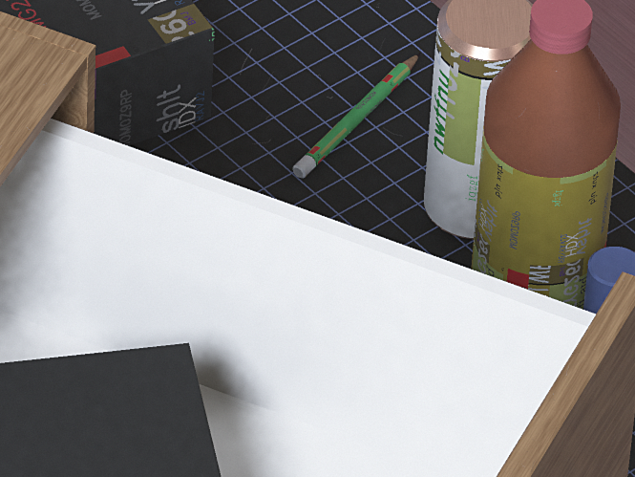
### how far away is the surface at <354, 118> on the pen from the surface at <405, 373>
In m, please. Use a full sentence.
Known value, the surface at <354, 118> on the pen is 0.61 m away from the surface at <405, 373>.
Measured point to point, the surface at <354, 118> on the pen and the surface at <405, 373> are 0.61 m apart.

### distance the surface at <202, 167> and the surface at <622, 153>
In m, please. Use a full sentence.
Between the surface at <202, 167> and the surface at <622, 153>, the distance is 1.22 m.

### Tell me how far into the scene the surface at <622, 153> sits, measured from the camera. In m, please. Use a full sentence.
The camera depth at the surface at <622, 153> is 4.17 m.

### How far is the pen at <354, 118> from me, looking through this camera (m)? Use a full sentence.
Along the camera's viewing axis, the pen at <354, 118> is 3 m out.

